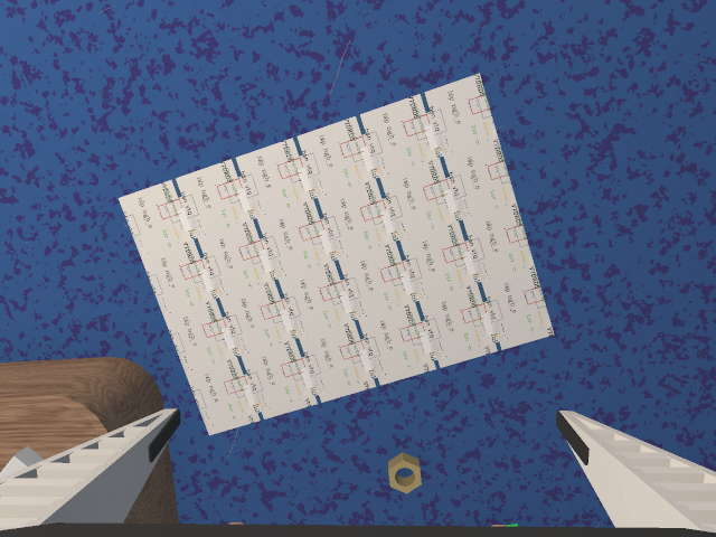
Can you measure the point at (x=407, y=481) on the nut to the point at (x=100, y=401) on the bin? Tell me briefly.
247 millimeters
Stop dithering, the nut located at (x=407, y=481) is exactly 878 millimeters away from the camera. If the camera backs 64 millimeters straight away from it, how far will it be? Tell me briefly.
That comes to 942 millimeters.
